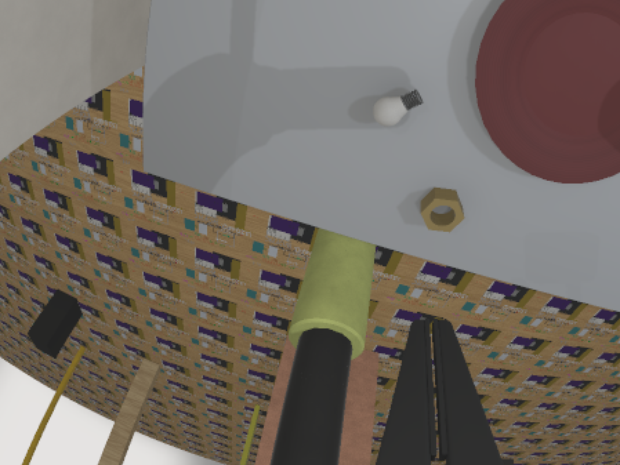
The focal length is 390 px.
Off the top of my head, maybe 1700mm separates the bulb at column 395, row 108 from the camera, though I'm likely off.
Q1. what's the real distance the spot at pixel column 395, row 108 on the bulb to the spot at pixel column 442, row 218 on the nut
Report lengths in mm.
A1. Somewhere around 111mm.

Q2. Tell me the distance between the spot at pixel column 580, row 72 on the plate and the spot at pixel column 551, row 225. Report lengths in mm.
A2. Estimated: 145mm.

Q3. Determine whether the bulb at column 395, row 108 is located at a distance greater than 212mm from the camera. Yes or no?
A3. yes

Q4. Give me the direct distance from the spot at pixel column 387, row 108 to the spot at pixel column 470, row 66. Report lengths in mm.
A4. 67mm

